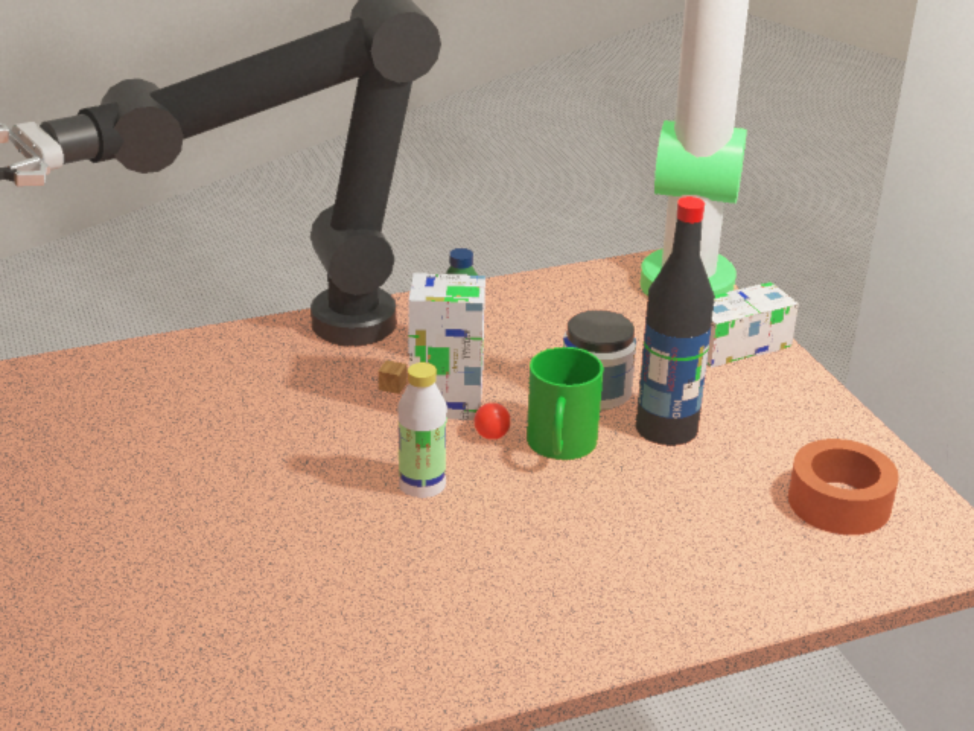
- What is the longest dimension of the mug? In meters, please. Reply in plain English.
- The span of the mug along its longest direction is 0.13 m.
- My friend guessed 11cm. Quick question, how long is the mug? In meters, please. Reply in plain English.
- The longest visible dimension of the mug is 0.13 m.
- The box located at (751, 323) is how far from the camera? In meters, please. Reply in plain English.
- Relative to the camera, the box located at (751, 323) sits at a depth of 1.86 m.
